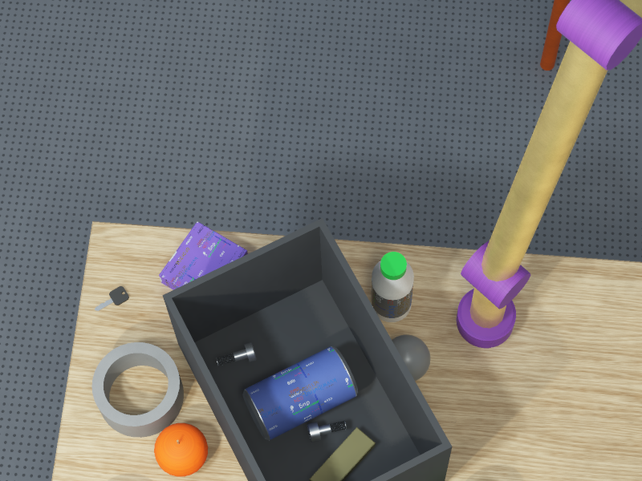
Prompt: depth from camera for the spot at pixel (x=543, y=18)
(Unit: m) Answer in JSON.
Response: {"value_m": 3.11}

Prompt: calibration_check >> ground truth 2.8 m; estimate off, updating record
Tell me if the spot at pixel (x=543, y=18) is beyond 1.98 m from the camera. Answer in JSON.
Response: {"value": true}

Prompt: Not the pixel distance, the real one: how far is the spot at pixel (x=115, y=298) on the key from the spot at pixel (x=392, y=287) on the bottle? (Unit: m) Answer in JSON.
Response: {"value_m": 0.32}

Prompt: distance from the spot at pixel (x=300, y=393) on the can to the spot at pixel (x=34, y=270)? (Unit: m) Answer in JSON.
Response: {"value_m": 1.12}

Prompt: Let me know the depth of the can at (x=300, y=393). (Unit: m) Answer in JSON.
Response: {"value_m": 1.62}

